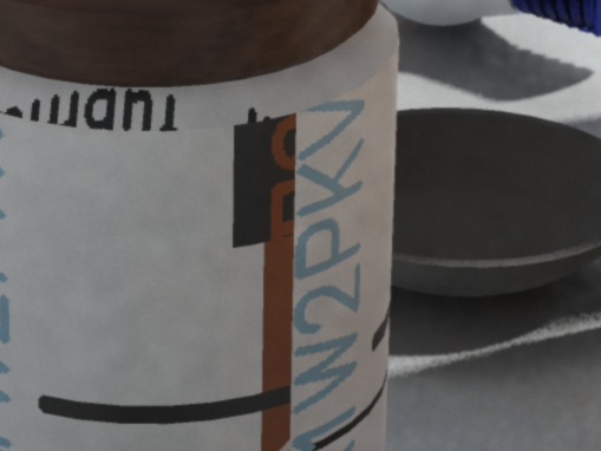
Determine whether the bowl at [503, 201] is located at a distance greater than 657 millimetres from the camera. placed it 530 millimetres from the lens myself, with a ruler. no
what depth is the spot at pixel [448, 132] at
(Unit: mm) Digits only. 537
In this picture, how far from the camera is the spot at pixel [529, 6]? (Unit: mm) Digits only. 585
